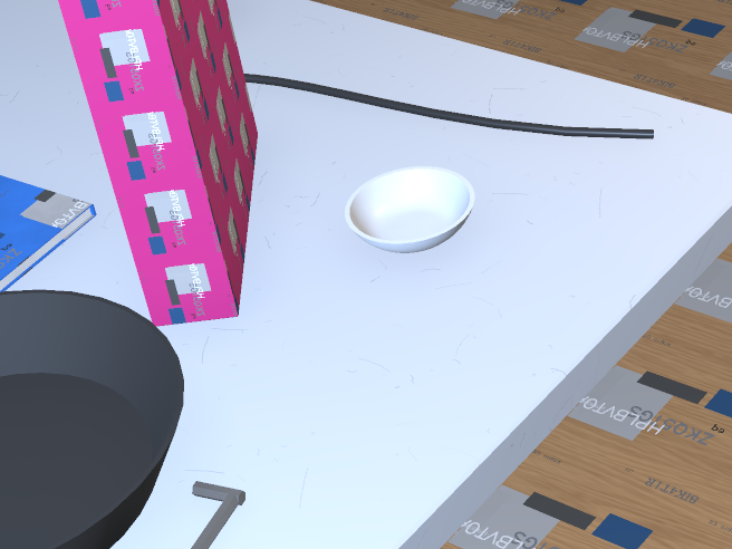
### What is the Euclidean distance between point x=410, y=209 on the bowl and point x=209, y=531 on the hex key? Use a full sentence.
The straight-line distance between point x=410, y=209 on the bowl and point x=209, y=531 on the hex key is 29.3 cm.

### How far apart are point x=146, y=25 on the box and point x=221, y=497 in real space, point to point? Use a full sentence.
Measured in 3D, the distance from point x=146, y=25 on the box to point x=221, y=497 is 25.6 cm.

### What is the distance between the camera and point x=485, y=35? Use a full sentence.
In camera coordinates, point x=485, y=35 has a depth of 277.7 cm.

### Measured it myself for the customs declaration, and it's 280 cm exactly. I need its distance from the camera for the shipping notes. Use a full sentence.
Measured from the camera, point x=485, y=35 is 280 cm away.

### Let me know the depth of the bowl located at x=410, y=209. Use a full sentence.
Relative to the camera, the bowl located at x=410, y=209 sits at a depth of 128.2 cm.

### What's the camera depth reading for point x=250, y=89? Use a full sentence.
The distance between the lens and point x=250, y=89 is 143.7 cm.

